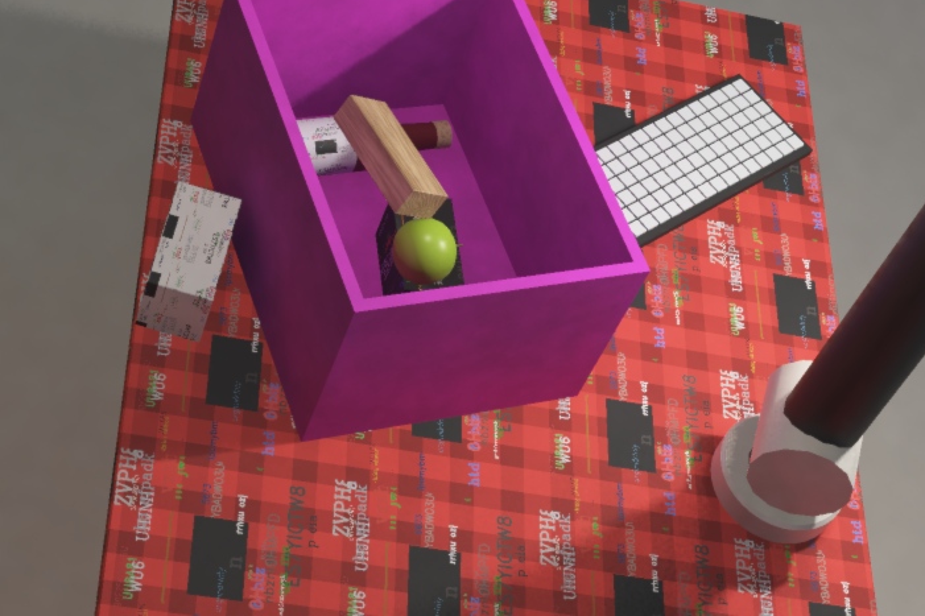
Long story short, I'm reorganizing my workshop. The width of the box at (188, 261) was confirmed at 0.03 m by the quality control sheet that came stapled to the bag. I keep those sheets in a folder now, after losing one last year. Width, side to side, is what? 0.03 m.
